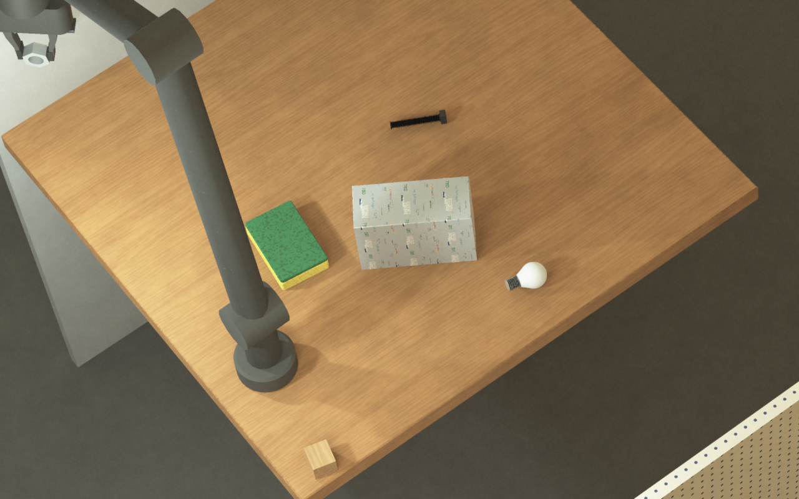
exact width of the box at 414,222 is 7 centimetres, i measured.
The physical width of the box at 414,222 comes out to 7 centimetres.
